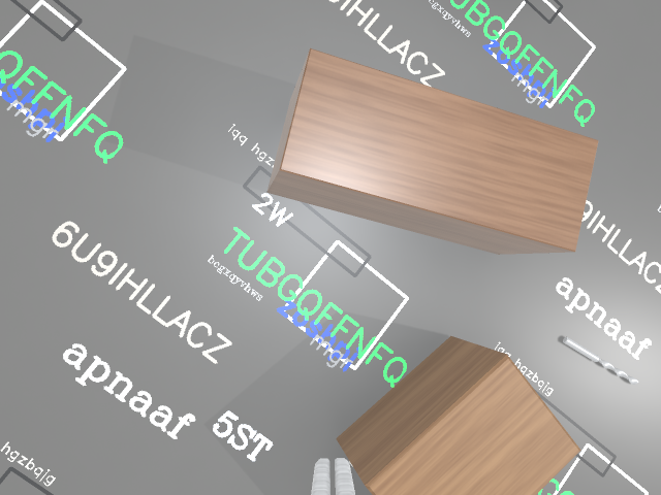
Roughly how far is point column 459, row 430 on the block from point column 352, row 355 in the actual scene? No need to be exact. 7 cm
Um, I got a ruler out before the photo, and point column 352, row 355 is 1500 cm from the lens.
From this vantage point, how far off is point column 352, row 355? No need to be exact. Roughly 29 cm. The 1500 cm figure must have the wrong number or unit.
